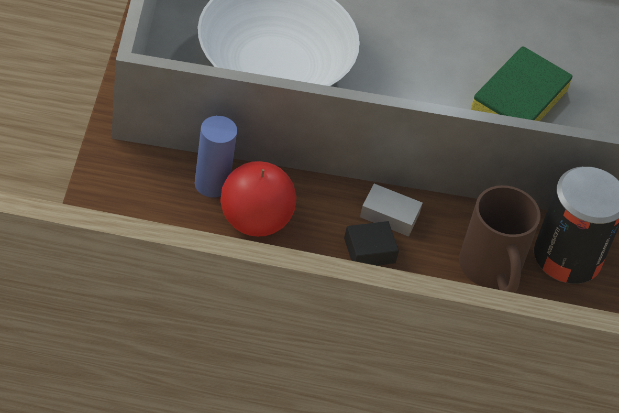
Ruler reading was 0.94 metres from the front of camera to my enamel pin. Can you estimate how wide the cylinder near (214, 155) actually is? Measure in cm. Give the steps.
Depth ≈ 172.4 cm
Opposite edges: (198, 154), (232, 158)
Apparent size = √((232 − 198)² + (158 − 154)²) = 34 px
Focal length ≈ 1690 px
Real size = depth × apparent size ÷ focal length = 172.4 × 34 ÷ 1690 = 3.5 cm
